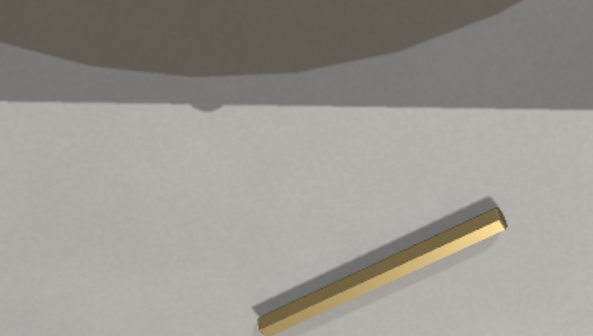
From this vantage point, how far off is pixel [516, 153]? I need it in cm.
approximately 12.8 cm
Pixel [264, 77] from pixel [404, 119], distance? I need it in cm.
approximately 1.8 cm
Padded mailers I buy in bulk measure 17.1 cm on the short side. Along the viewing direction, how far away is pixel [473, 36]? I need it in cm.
approximately 11.9 cm
